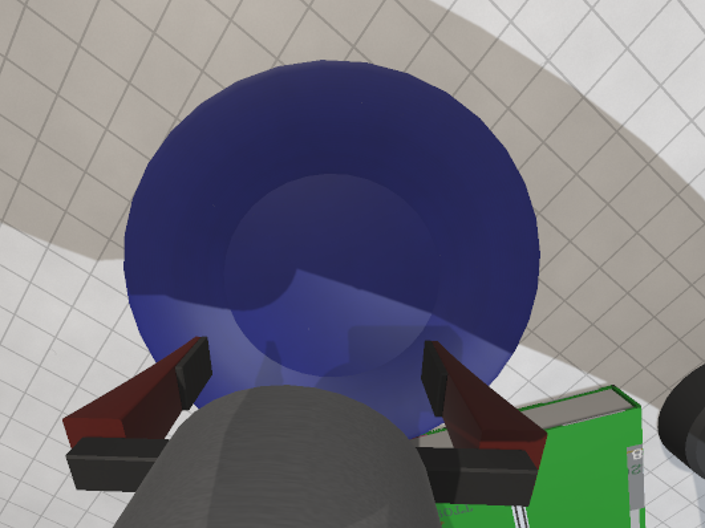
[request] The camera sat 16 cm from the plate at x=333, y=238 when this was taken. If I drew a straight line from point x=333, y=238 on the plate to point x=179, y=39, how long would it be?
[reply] 11.2 cm
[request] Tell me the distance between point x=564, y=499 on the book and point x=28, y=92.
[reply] 36.7 cm
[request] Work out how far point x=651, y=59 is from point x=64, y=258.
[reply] 30.1 cm
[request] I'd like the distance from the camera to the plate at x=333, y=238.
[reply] 16 cm
